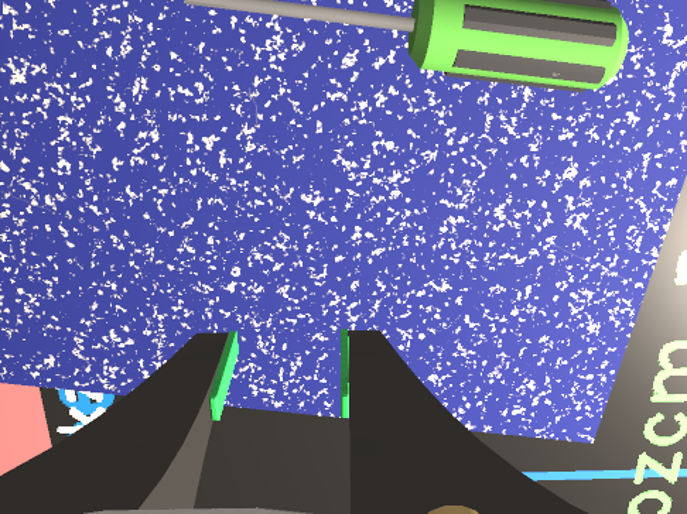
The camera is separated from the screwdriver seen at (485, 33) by 14.5cm.
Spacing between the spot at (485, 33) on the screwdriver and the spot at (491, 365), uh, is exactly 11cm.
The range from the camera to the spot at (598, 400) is 21.8cm.
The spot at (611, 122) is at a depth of 18cm.
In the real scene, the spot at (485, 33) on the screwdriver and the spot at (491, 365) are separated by 11cm, point to point.
